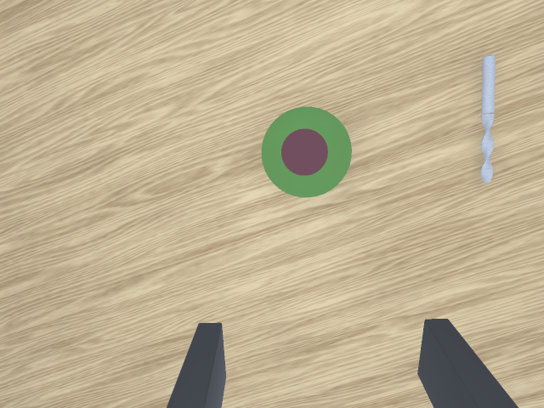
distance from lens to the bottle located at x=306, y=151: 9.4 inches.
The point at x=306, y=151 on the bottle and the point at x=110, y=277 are 11.9 inches apart.
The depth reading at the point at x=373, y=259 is 15.3 inches.
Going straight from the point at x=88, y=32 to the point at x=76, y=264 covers 10 inches.
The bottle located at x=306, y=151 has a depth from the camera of 9.4 inches.
